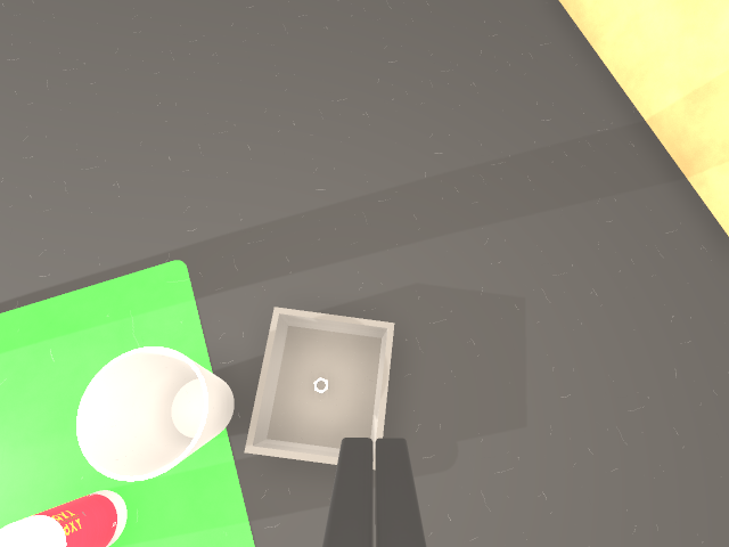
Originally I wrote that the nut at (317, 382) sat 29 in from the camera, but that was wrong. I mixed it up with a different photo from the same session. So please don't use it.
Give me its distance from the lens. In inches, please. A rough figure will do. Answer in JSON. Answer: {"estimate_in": 14}
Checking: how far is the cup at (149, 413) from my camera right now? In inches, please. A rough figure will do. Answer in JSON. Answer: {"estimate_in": 13}
